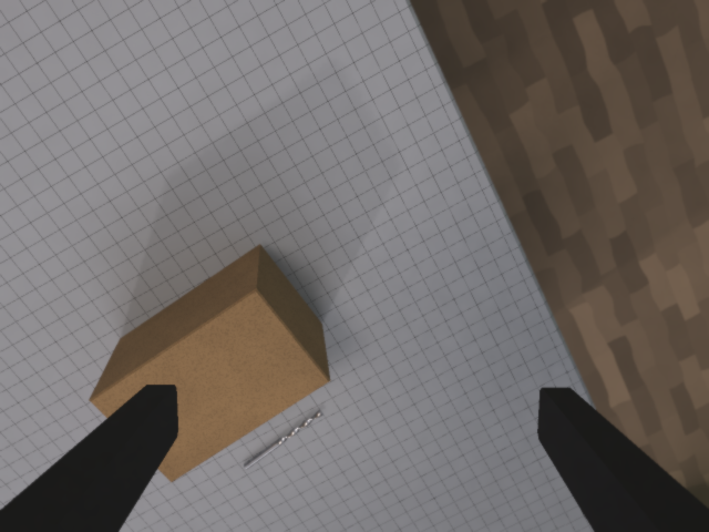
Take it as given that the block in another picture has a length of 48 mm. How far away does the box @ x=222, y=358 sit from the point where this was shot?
276 mm
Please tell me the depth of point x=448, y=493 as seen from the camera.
391 mm
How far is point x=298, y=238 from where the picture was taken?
324 mm
